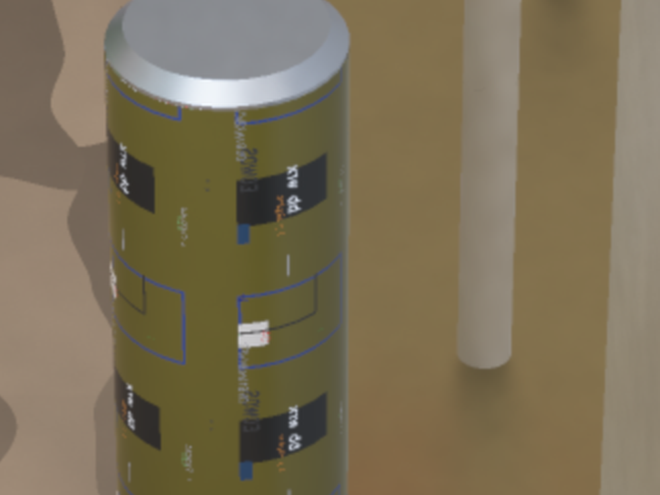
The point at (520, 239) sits 257.7 cm from the camera.
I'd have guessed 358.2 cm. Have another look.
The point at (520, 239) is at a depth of 257.7 cm.
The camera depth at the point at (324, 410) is 107 cm.
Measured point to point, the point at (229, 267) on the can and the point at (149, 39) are 5.3 cm apart.
